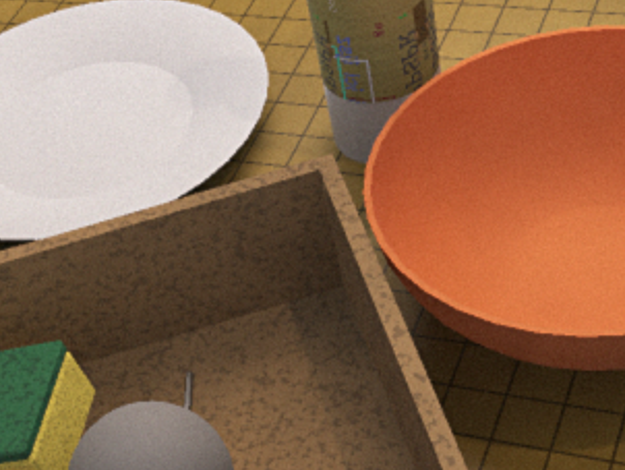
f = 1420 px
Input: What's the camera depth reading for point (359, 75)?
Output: 0.696m from the camera.
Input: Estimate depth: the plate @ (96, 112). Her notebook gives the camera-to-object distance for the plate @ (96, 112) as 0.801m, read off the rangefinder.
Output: The depth is 0.801m.
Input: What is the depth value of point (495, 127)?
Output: 0.691m from the camera.
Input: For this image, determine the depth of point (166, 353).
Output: 0.656m from the camera.
